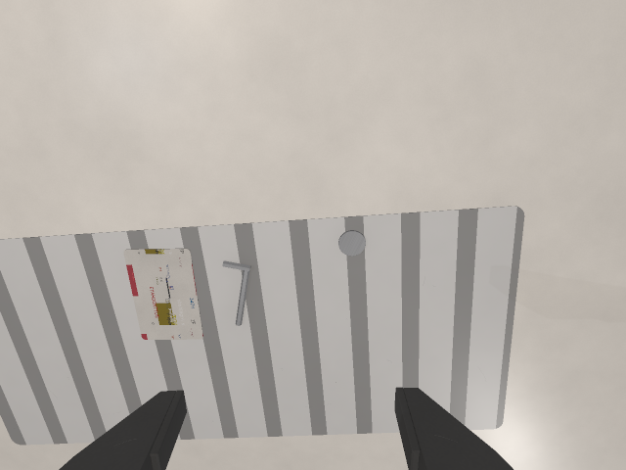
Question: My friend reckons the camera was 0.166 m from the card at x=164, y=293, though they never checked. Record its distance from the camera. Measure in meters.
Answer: approx. 0.372 m

